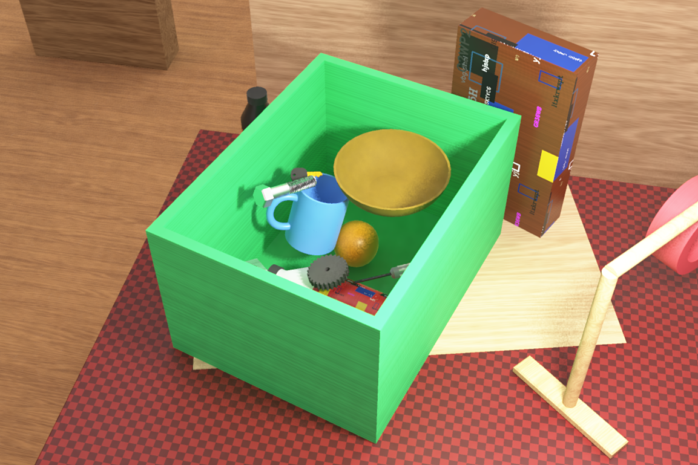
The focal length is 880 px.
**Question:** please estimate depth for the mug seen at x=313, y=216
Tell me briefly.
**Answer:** 45.3 in from the camera.

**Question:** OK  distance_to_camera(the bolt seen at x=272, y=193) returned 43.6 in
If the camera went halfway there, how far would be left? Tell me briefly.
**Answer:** Going by the figure you gave, it's 21.8 in.

